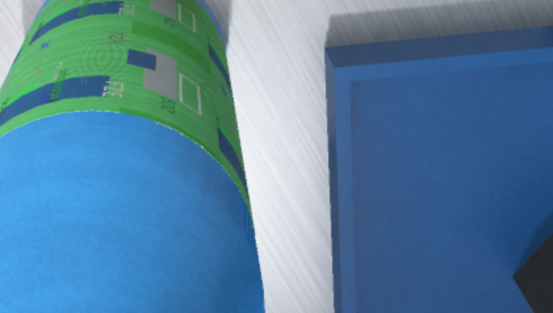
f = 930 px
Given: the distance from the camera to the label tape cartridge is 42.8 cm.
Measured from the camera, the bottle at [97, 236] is 15.9 cm away.
